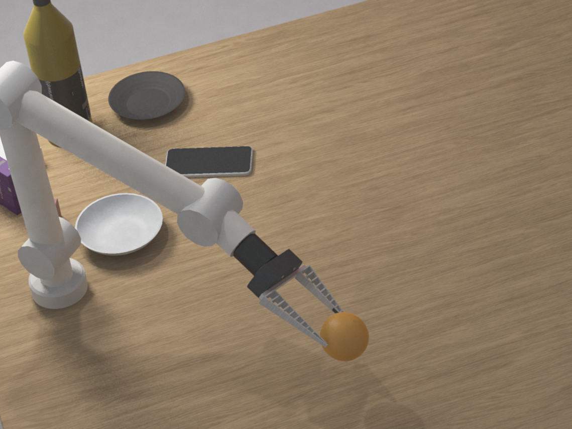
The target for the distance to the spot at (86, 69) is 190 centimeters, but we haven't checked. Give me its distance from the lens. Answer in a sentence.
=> The z-distance from the camera to the spot at (86, 69) is 419 centimeters.
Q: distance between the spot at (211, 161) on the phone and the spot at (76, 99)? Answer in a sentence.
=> A straight line from the spot at (211, 161) on the phone to the spot at (76, 99) would be 27 centimeters long.
